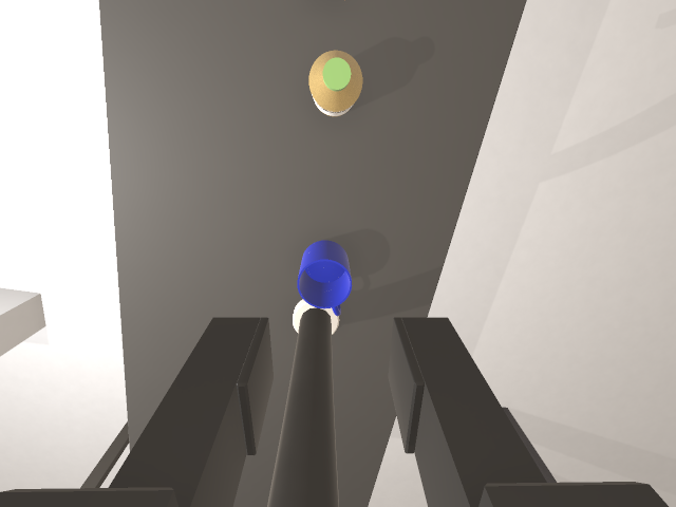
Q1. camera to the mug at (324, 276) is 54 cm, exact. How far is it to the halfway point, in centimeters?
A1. 27 cm

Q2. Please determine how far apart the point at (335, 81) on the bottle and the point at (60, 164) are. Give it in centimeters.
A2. 142.4 cm

